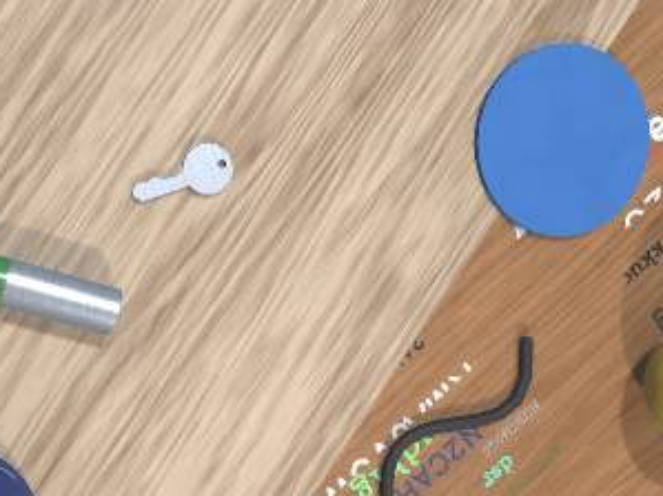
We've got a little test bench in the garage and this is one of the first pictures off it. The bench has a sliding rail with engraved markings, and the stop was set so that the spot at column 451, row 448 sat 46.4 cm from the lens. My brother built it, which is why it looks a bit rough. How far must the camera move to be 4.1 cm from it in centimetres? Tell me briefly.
It works out to 42.3 cm.
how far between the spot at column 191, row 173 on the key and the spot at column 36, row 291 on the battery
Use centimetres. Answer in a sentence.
The segment joining the spot at column 191, row 173 on the key and the spot at column 36, row 291 on the battery has a length of 8.8 cm.
